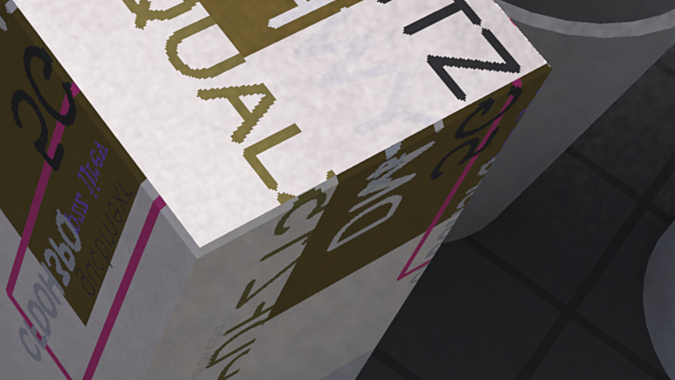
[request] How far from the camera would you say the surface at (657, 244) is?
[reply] It's 47 cm away.
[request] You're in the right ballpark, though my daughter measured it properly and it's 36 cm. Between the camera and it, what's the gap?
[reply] It's 36 cm, as stated.
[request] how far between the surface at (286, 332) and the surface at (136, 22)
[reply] I get 4.5 cm.
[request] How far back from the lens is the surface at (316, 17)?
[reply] The depth is 20.7 cm.
